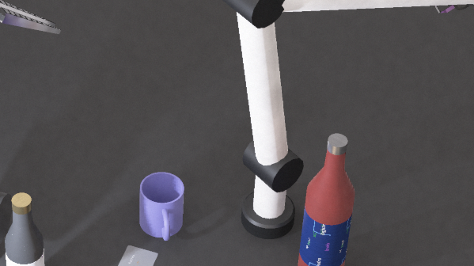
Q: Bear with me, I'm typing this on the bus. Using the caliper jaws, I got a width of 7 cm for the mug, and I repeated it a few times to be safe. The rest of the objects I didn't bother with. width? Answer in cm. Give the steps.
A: Physical size = 7.0 cm (from the question)
No estimate is needed, so the answer is 7.0 cm.
